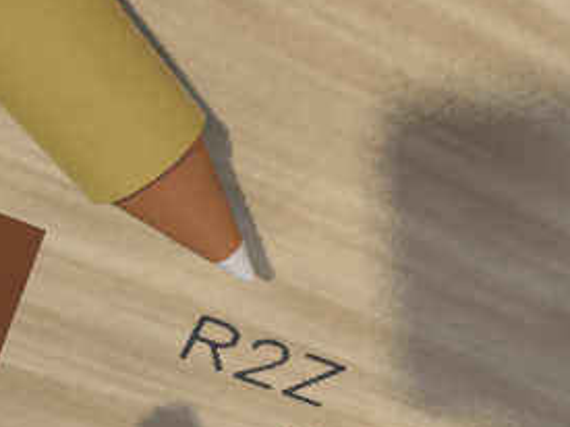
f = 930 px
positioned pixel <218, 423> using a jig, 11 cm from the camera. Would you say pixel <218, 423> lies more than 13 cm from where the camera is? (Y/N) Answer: N
